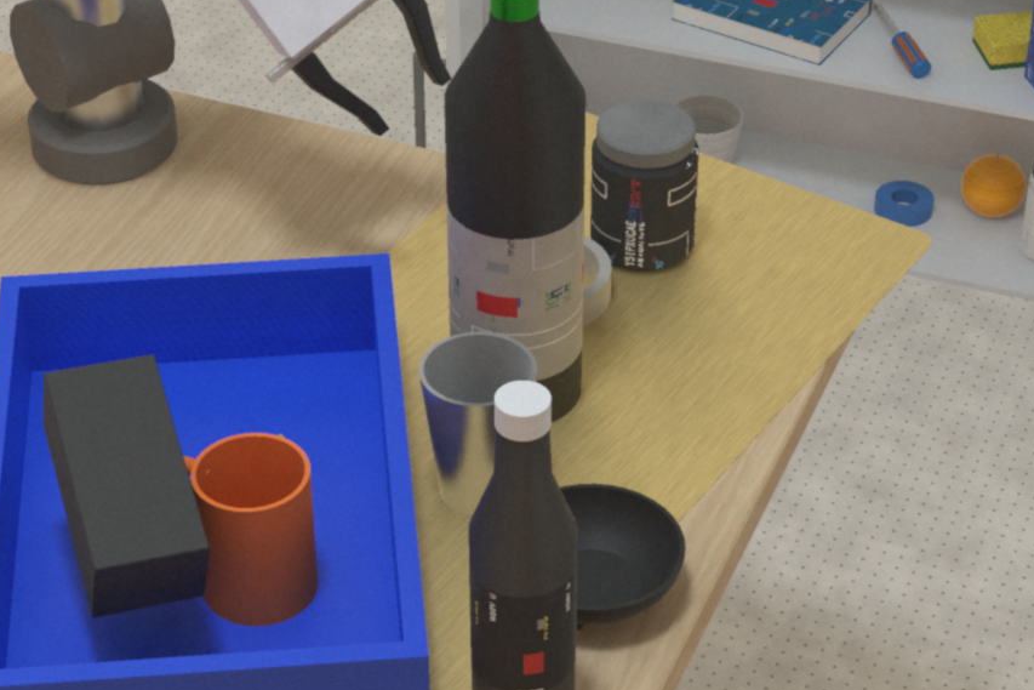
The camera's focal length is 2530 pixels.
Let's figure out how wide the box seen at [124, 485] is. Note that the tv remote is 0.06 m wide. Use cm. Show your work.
Depth ≈ 146.3 cm
Opposite edges: (62, 500), (185, 468)
Apparent size = √((185 - 62)² + (500 - 468)²) = 127 px
Physical size = depth × apparent size / focal length = 146.3 × 127 / 2530 = 7.3 cm
